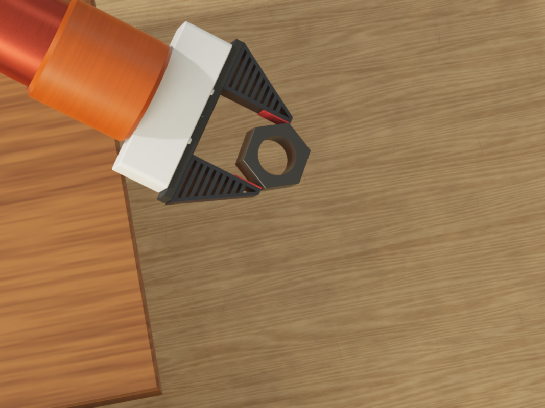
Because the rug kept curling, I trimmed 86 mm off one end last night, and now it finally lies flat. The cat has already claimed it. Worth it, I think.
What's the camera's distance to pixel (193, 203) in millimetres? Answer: About 1964 mm.
